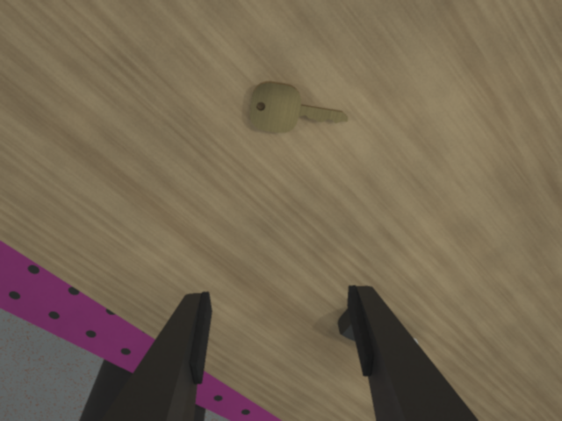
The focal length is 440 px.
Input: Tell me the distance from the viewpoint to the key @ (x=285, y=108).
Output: 7.7 inches
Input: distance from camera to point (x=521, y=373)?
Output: 11.6 inches
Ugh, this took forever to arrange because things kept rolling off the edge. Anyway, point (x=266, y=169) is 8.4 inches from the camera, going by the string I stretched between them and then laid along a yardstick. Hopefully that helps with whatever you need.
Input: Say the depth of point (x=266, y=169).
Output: 8.4 inches
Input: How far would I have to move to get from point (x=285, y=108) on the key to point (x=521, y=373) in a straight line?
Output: 9.6 inches
